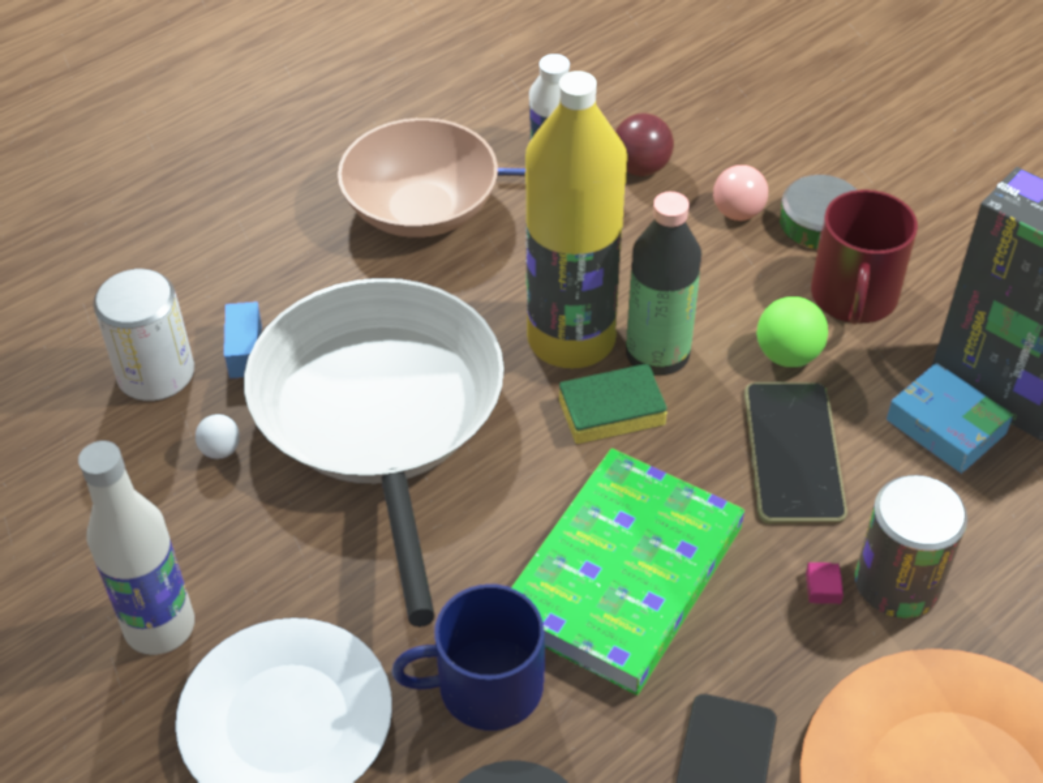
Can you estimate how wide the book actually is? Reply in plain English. The book: about 0.14 meters.
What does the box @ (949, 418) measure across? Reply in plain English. 0.09 meters, roughly.
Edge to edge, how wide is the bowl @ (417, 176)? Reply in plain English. 0.16 meters wide.
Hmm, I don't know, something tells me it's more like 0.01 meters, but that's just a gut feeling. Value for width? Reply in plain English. Roughly 0.16 meters.
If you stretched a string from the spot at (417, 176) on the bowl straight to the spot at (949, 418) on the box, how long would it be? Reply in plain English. 0.62 meters or so.
